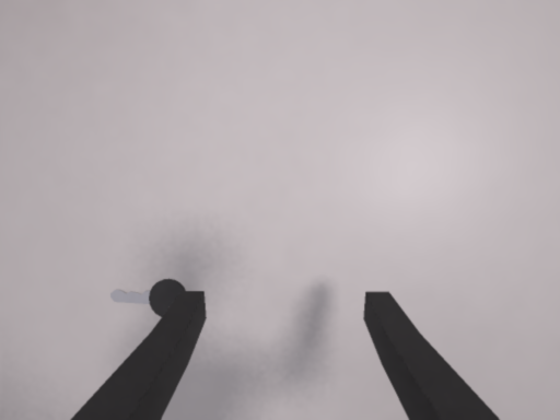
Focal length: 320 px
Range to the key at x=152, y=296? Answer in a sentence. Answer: The key at x=152, y=296 is at a depth of 208 millimeters.
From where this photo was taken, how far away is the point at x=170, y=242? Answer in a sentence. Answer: The point at x=170, y=242 has a depth from the camera of 209 millimeters.
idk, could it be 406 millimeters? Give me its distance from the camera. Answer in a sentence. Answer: In camera coordinates, the point at x=170, y=242 has a depth of 209 millimeters.
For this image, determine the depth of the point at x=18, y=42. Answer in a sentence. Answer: The point at x=18, y=42 is at a depth of 222 millimeters.
